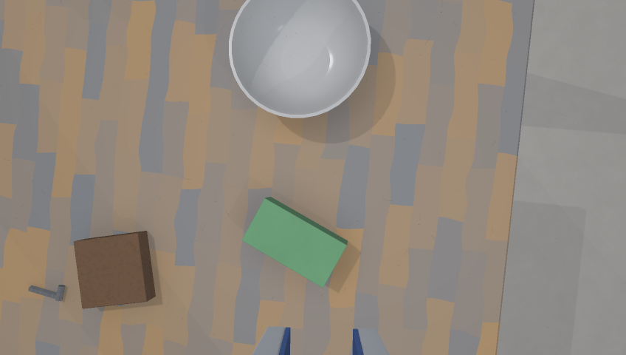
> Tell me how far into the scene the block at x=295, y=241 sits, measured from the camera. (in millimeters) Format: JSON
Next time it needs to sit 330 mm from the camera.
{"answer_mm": 396}
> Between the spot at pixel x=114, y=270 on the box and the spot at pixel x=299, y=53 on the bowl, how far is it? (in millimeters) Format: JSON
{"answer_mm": 302}
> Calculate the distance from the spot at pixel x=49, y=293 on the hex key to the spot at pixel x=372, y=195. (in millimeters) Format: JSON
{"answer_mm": 377}
